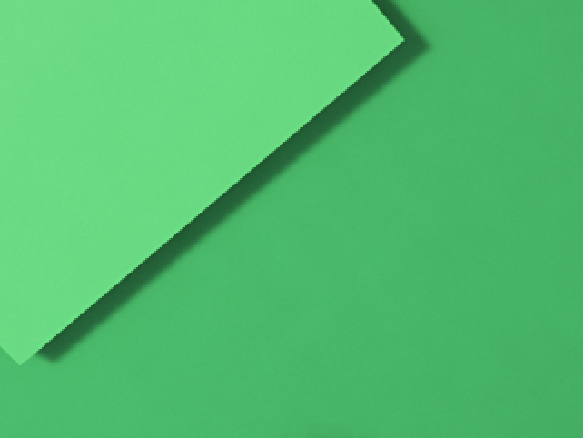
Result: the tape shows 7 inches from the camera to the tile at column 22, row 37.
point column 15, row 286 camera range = 7 inches
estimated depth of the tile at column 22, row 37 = 7 inches
